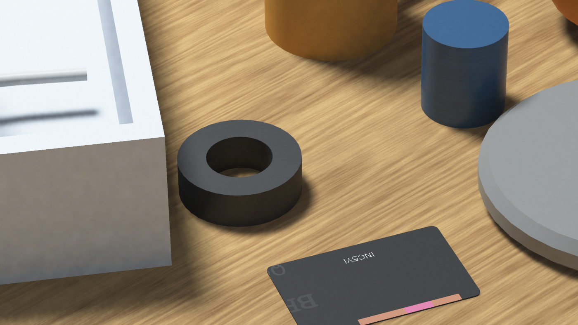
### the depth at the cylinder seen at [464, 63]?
121 centimeters

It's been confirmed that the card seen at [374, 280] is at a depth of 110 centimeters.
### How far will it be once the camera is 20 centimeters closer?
90 centimeters

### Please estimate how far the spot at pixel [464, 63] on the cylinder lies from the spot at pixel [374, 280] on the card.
12.7 centimeters

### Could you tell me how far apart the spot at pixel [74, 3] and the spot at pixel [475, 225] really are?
26.6 centimeters

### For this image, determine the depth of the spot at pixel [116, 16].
114 centimeters

